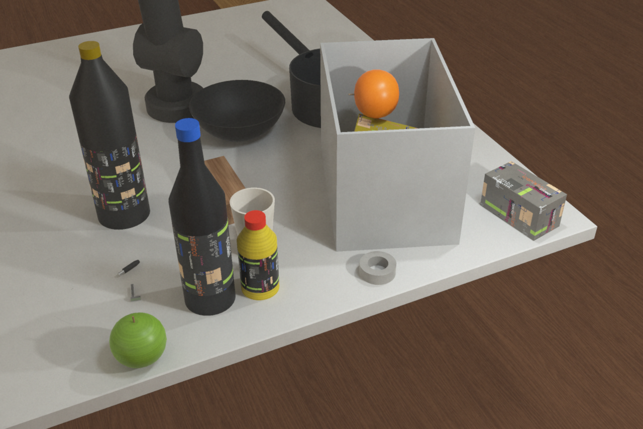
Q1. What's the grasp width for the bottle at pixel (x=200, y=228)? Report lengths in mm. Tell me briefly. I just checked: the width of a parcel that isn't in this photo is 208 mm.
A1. I'd put it at 73 mm.

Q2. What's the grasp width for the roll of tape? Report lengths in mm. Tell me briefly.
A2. It measures about 56 mm.

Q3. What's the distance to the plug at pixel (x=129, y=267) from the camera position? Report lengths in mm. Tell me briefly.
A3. Its depth is about 1183 mm.

